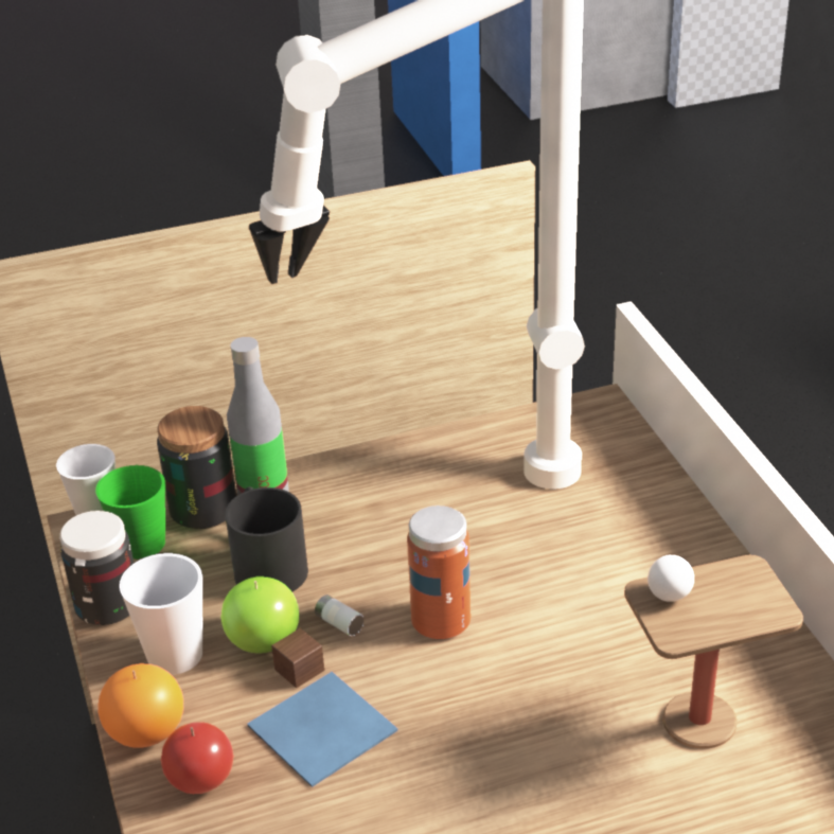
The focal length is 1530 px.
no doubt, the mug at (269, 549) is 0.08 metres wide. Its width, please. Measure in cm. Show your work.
Physical size = 8.0 cm, as given
No estimate is needed, so the answer is 8.0 cm.
